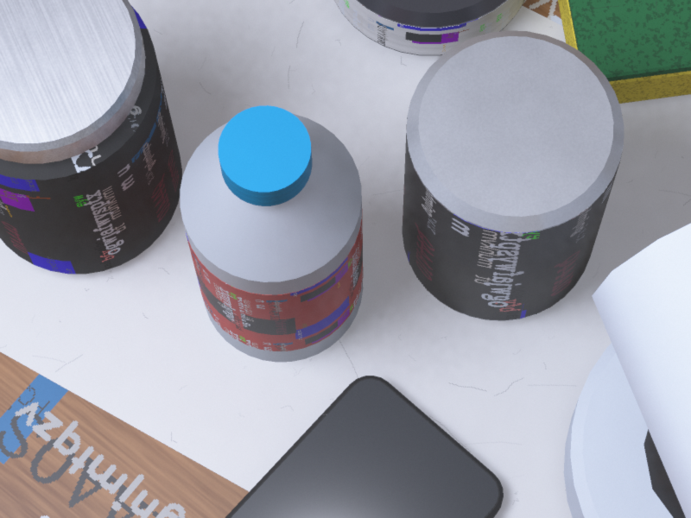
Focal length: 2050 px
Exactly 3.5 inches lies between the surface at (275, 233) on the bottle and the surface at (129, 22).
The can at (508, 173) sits 27.4 inches from the camera.
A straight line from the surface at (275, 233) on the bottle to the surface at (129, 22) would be 3.5 inches long.
